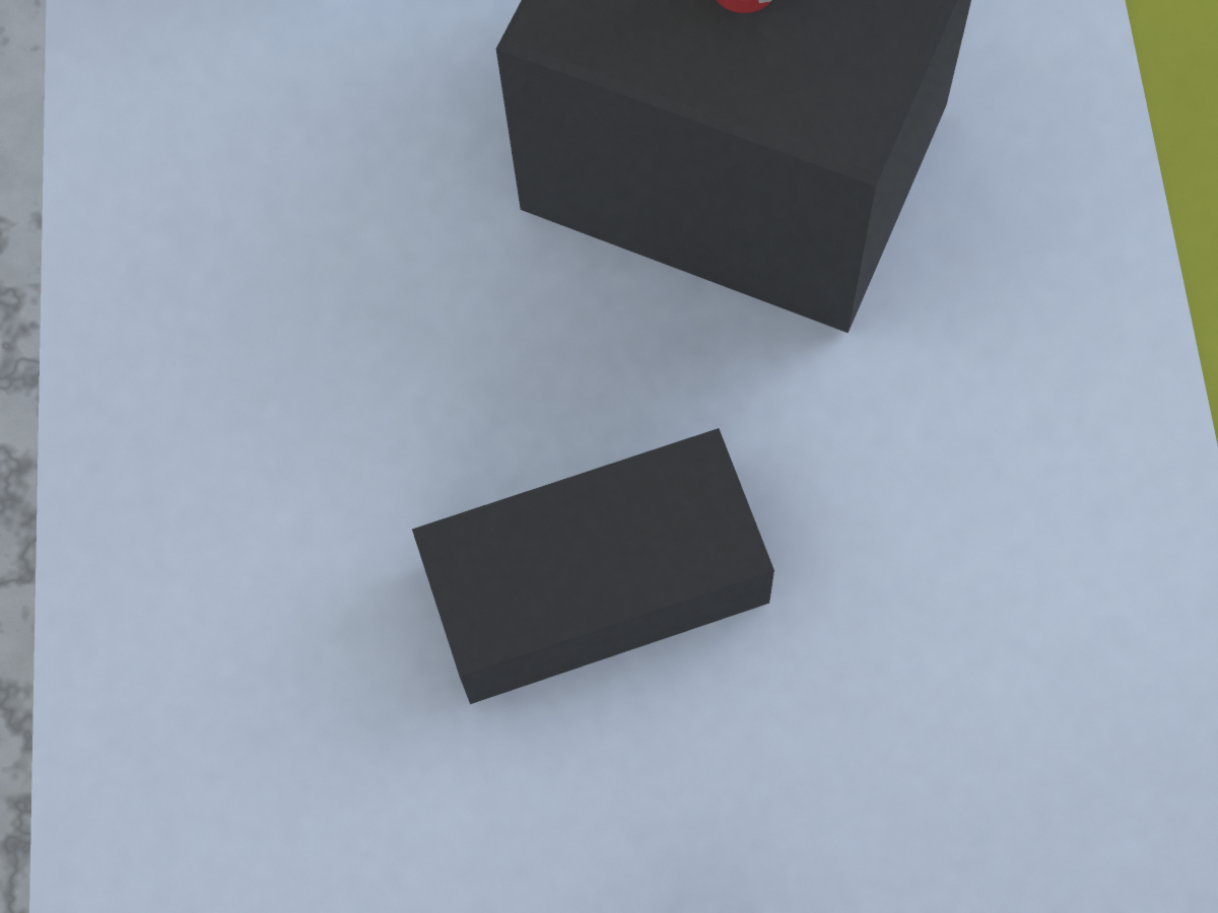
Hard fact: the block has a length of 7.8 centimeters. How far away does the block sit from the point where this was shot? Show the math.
Physical span = 7.8 cm (from the question)
Edge pixels: (440, 616), (751, 513)
Apparent span = √((751 − 440)² + (616 − 513)²) = 328 px
Focal length ≈ 2030 px
Distance = focal length × physical span / apparent span = 2030 × 7.8 / 328 = 48.3 cm
